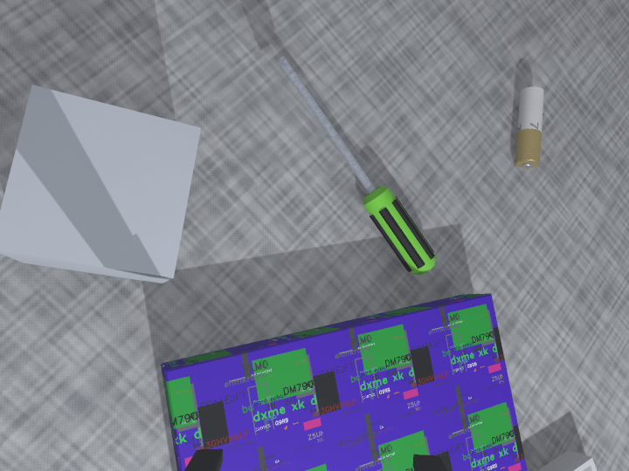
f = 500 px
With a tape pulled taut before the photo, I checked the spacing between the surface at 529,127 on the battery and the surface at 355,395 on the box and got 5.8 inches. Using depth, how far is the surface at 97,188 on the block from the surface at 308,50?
I get 4.4 inches.
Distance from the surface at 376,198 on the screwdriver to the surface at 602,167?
Straight line: 5.5 inches.
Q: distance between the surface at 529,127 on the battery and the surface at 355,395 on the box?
Using the given value, 5.8 inches.
